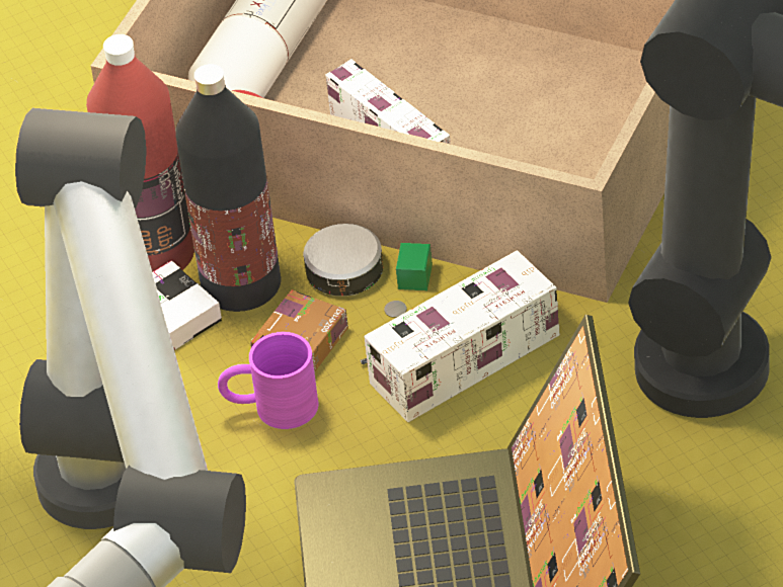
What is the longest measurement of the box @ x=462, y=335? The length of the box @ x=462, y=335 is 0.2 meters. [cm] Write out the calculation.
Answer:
Actual span = 20.0 cm (given)
Answer: 20.0 cm
